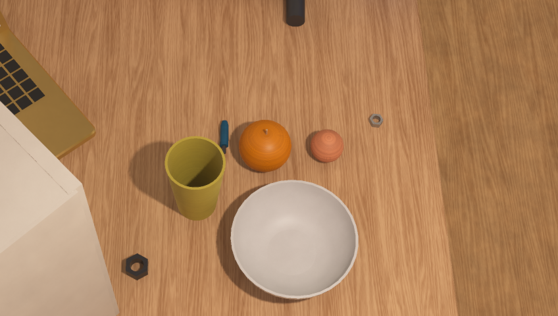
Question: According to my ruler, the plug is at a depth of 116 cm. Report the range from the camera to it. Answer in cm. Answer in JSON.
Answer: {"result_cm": 116}

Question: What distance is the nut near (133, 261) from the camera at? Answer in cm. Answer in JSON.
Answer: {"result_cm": 107.5}

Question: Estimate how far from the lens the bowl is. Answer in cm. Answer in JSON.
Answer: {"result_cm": 110.6}

